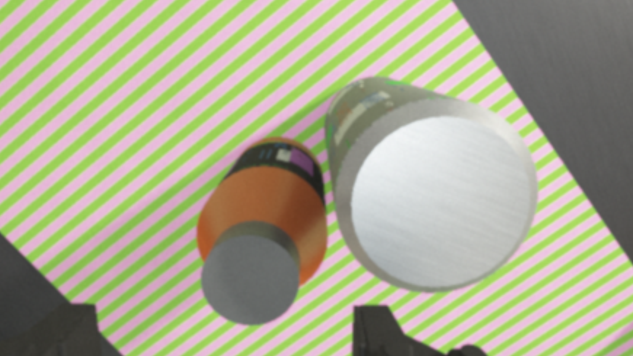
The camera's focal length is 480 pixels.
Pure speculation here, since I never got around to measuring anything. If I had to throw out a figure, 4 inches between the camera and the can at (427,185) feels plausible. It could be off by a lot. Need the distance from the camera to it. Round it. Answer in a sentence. It's 5 inches away.
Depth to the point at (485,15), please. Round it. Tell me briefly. Approximately 9 inches.
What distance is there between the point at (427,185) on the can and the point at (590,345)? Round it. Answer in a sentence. It comes to 9 inches.
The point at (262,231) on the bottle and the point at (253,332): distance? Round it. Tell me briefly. Straight line: 6 inches.
